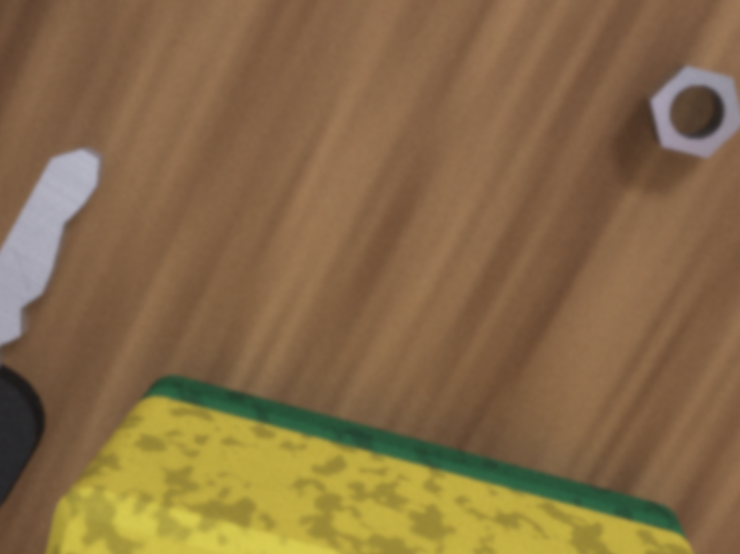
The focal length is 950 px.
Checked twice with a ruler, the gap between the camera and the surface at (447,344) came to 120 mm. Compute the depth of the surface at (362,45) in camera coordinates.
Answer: 111 mm from the camera.
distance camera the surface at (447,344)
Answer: It's 120 mm.
